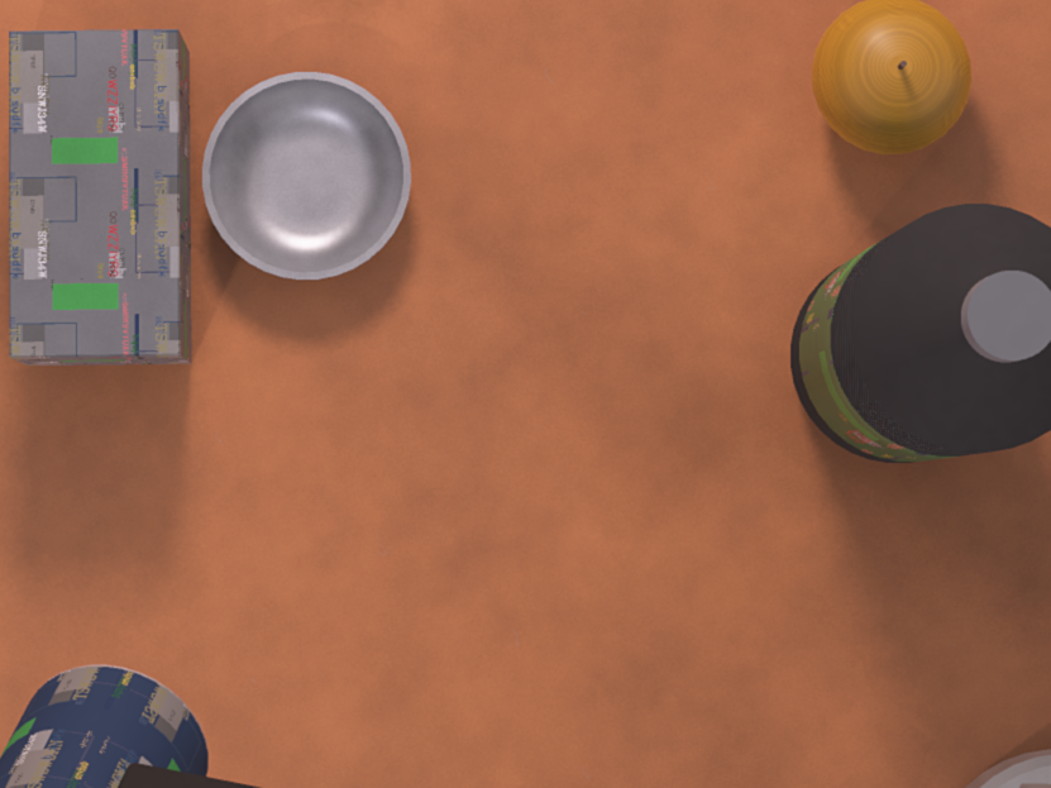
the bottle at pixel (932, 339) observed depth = 1.31 metres.
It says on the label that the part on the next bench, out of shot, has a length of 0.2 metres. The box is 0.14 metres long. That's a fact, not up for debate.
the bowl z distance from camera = 1.68 metres.
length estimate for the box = 0.14 metres.
